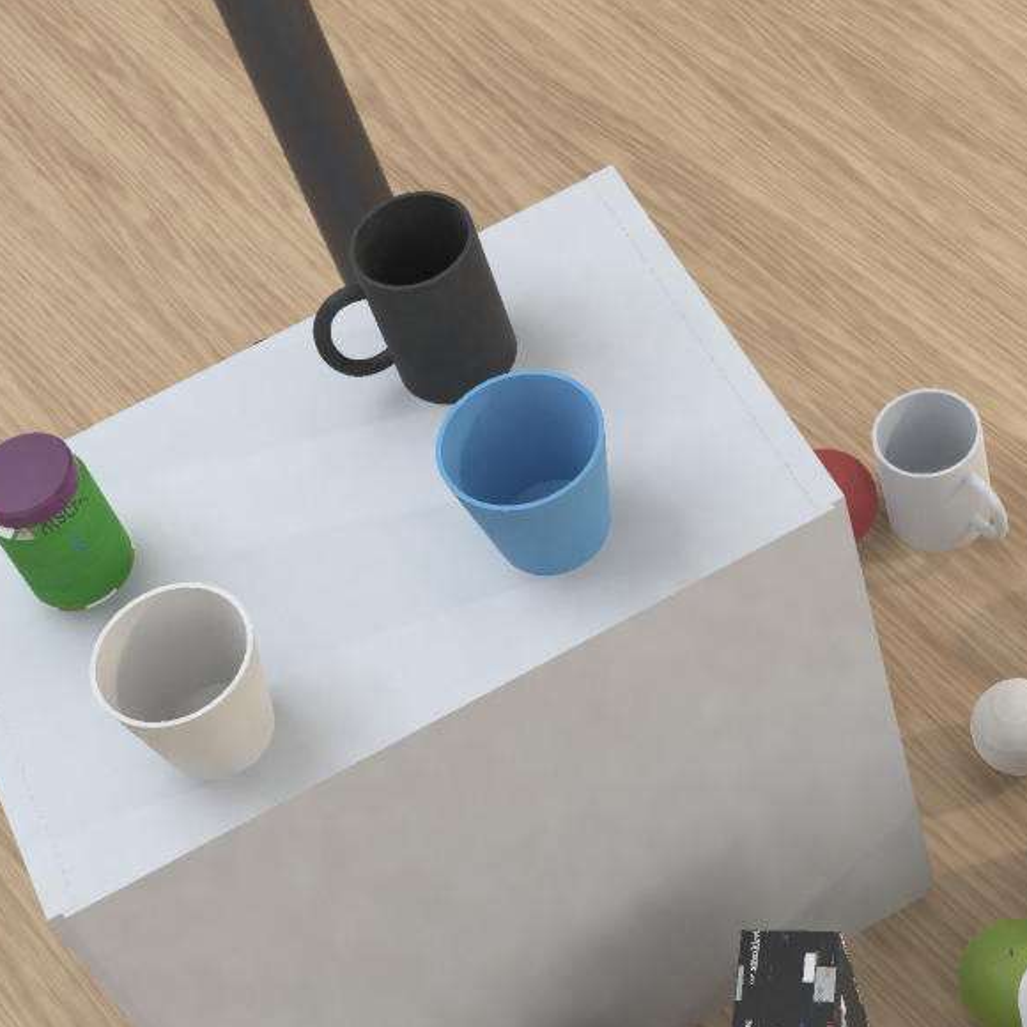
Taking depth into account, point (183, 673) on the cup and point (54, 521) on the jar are 0.11 meters apart.
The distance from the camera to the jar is 1.45 meters.
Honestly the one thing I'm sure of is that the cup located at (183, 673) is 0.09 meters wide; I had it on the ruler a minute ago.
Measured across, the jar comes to 0.06 meters.
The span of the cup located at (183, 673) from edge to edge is 0.09 meters.
